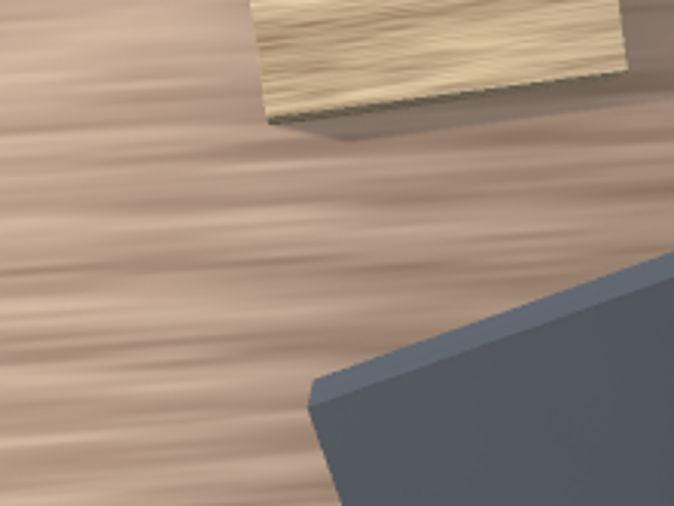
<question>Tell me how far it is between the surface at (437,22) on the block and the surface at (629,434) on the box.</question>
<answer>about 10 cm</answer>
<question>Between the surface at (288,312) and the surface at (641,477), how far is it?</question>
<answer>about 10 cm</answer>
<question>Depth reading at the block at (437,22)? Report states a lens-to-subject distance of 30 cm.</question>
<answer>30 cm</answer>
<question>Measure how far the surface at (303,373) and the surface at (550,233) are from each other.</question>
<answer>about 7 cm</answer>
